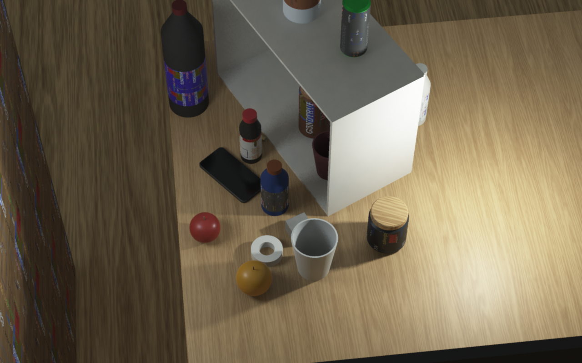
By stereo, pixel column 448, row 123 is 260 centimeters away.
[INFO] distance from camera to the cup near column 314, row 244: 239 centimeters
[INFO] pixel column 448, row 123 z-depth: 260 centimeters
